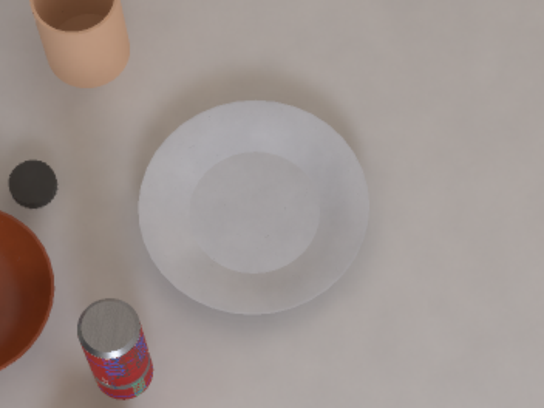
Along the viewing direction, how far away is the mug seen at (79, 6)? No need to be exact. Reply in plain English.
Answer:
In camera coordinates, the mug seen at (79, 6) has a depth of 1.8 meters.
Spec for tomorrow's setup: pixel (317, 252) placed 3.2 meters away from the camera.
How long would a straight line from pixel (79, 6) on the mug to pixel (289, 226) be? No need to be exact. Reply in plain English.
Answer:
Pixel (79, 6) on the mug and pixel (289, 226) are 0.3 meters apart.
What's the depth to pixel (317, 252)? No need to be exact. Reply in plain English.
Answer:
The camera sees pixel (317, 252) at a depth of 1.7 meters.
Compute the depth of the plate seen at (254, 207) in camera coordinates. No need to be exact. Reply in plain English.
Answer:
In camera coordinates, the plate seen at (254, 207) has a depth of 1.7 meters.
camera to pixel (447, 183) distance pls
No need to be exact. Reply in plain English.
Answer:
The camera sees pixel (447, 183) at a depth of 1.7 meters.
